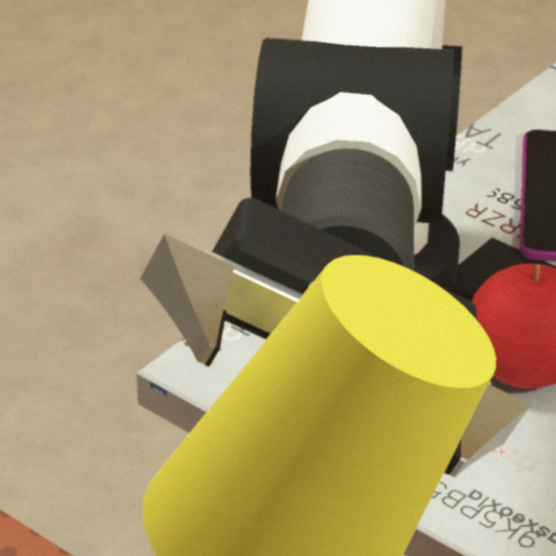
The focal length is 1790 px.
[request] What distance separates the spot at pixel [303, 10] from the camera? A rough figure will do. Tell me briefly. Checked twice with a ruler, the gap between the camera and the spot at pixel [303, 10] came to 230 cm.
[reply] According to the information above, 230 cm.
